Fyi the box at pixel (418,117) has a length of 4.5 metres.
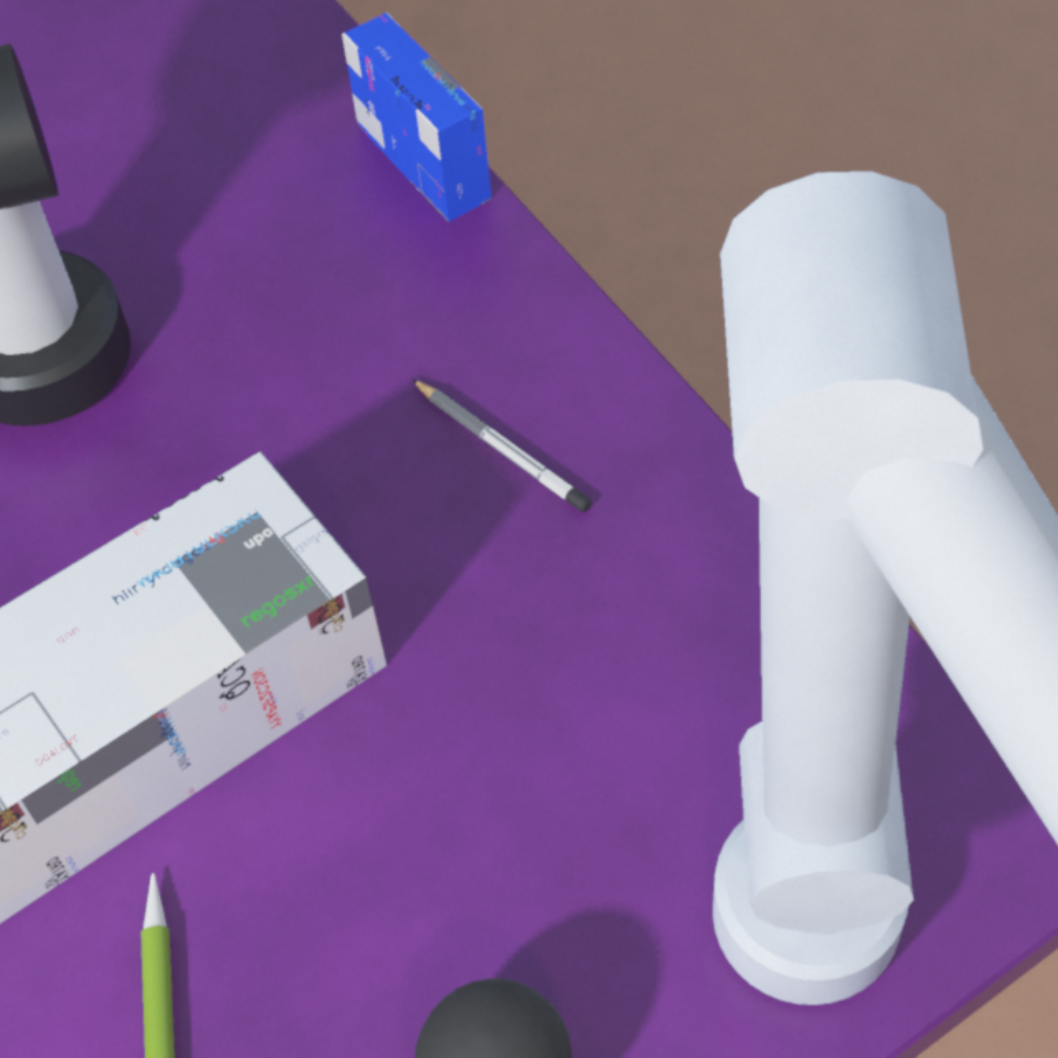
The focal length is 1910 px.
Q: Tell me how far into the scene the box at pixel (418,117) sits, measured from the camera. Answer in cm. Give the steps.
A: 4.5 metres can't be right, so I'll go by the picture.
Real size ≈ 10.4 cm
Opposite edges: (343, 34), (490, 192)
Size in the image = √((490 − 343)² + (192 − 34)²) = 216 px
Distance = focal length × real size ÷ size in the image = 1910 × 10.4 ÷ 216 = 92.0 cm
